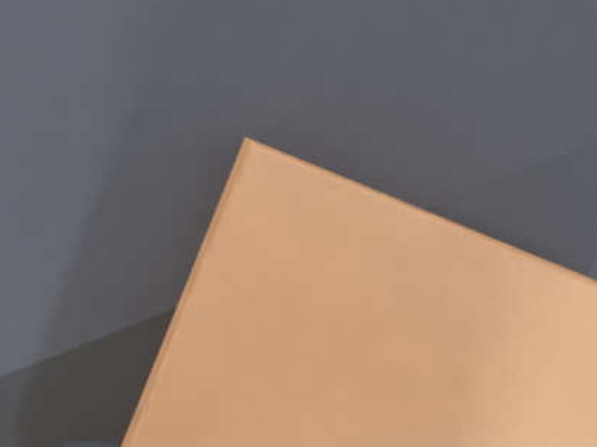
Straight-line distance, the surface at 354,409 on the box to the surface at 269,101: 8.7 cm.
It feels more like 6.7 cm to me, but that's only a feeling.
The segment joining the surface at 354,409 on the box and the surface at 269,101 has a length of 8.7 cm.
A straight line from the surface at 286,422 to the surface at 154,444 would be 3.1 cm long.
